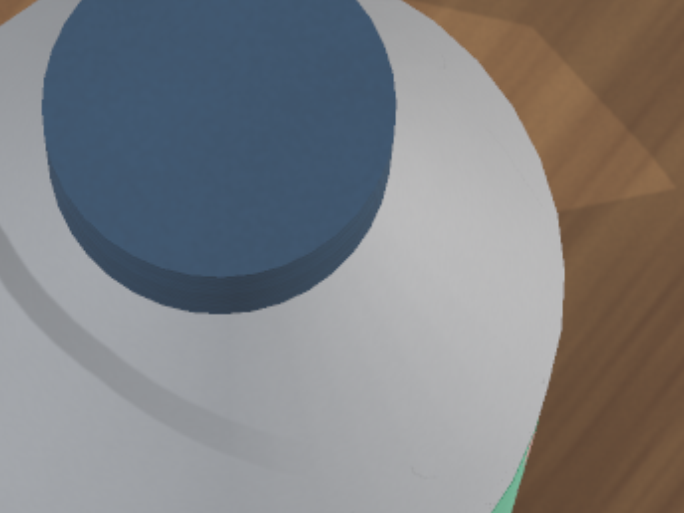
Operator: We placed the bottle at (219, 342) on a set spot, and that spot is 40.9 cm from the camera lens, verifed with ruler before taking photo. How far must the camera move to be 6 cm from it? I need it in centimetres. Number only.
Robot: 34.9
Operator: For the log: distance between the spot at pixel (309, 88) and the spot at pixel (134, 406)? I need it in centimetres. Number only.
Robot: 4.2
